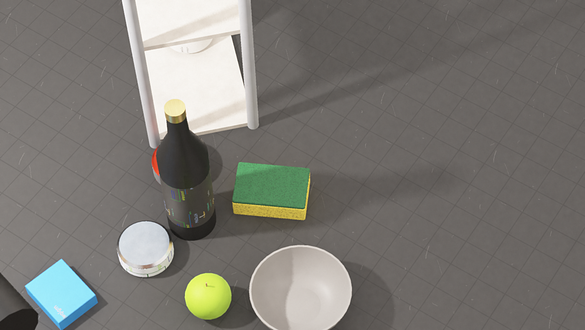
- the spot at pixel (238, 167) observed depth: 2.05 metres
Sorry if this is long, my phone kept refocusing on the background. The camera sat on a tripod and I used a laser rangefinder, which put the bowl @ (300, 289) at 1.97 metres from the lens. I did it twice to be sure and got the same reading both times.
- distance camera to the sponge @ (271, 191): 2.03 metres
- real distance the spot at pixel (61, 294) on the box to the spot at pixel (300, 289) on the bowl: 0.36 metres
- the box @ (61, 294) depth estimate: 1.95 metres
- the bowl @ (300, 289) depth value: 1.97 metres
